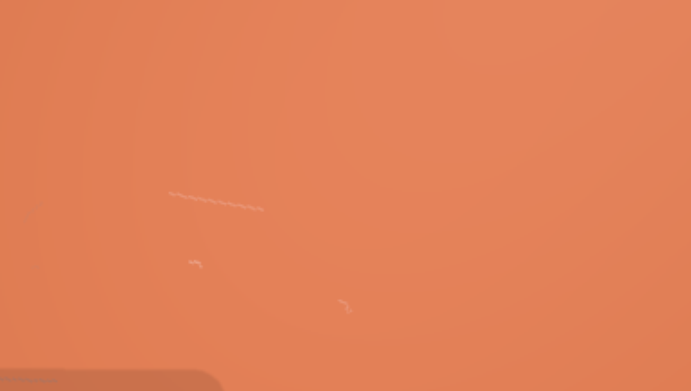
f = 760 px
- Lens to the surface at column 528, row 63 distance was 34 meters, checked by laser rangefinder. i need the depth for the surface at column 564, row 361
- About 0.175 meters
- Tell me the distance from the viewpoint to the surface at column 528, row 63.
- That 34 meters doesn't fit this picture. I'd estimate 0.186 meters.
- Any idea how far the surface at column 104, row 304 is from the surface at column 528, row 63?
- About 0.11 meters
